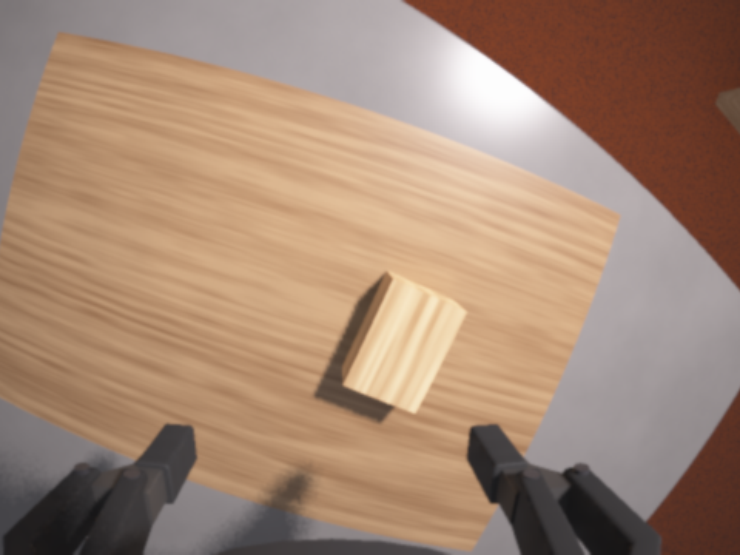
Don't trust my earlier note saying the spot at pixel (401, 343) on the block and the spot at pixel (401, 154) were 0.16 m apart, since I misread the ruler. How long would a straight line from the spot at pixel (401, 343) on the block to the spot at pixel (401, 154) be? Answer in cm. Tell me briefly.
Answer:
Close to 9.5 cm.
